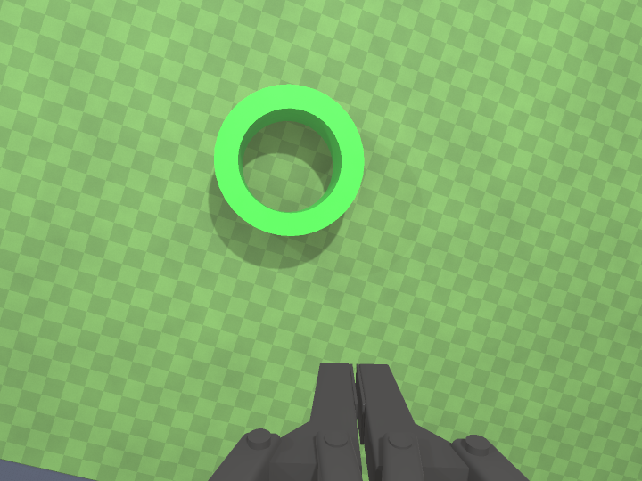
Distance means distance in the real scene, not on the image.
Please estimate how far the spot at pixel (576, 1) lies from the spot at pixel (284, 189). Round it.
approx 0.31 m
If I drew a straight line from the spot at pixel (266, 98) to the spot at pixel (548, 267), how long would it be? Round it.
My estimate is 0.29 m.
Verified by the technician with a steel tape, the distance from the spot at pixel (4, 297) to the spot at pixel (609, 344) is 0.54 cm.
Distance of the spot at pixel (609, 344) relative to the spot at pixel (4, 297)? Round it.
It looks closer to 0.54 m, so I'd double-check that 0.54 cm.
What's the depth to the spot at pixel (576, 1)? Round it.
Maybe 0.38 m.
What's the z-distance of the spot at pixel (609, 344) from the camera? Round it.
Around 0.41 m.
